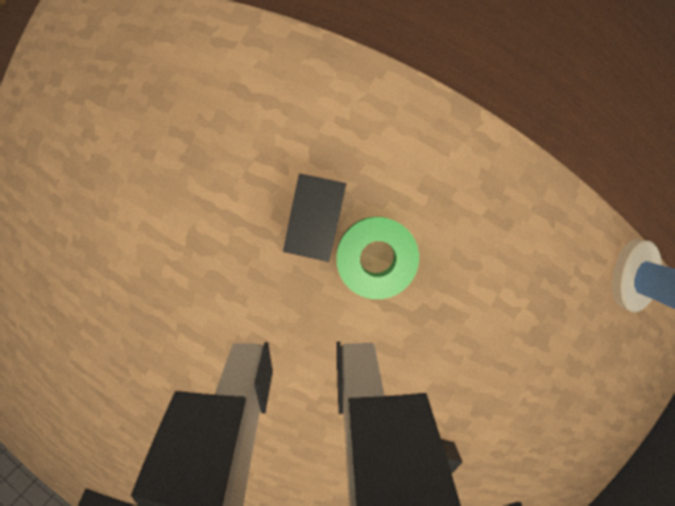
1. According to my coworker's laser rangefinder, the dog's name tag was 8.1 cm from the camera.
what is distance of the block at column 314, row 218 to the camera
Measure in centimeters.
25.7 cm.
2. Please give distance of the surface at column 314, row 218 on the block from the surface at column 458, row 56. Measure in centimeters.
94.1 cm.
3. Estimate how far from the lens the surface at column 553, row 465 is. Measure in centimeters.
34.3 cm.
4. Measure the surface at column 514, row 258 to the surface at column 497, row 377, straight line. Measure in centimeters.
13.5 cm.
